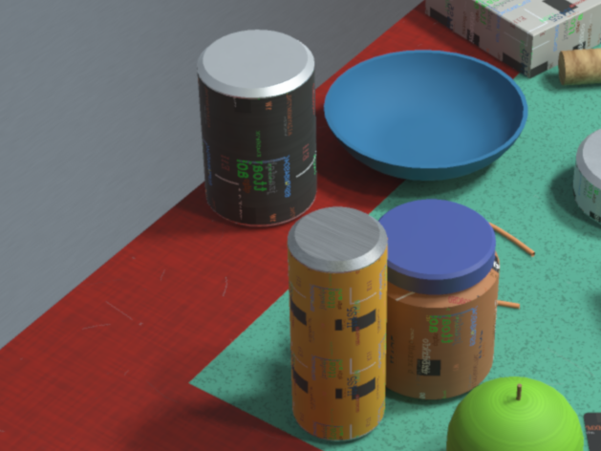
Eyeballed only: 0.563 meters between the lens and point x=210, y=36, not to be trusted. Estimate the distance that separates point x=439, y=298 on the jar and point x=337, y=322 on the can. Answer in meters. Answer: Approximately 0.067 meters.
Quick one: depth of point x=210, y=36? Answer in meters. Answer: The depth is 2.59 meters.
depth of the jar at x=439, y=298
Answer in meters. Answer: Roughly 0.954 meters.
